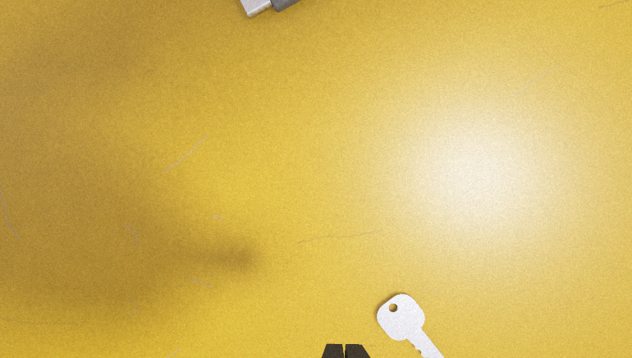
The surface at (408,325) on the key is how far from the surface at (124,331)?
~12.3 cm
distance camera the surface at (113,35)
~19.7 cm
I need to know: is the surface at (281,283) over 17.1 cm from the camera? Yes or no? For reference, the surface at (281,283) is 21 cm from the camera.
yes
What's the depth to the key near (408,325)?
~20.9 cm
